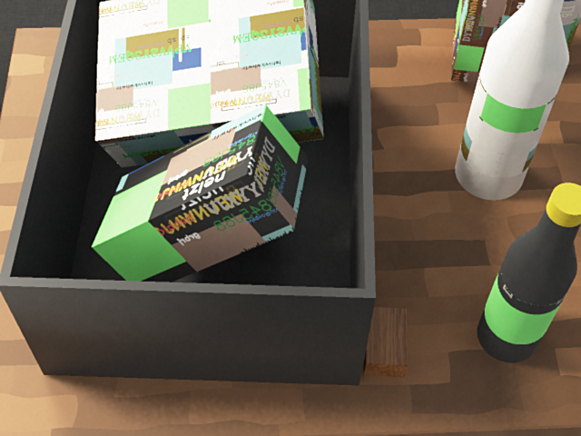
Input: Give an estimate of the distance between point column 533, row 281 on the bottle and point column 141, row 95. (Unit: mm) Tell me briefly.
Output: 390mm or so.
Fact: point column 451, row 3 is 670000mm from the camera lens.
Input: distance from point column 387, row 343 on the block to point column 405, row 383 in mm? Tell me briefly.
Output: Estimated: 44mm.
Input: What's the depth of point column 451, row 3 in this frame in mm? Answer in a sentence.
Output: Roughly 2144mm. The 670000mm figure must have the wrong number or unit.
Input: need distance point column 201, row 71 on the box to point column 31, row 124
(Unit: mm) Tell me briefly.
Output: Just about 290mm.
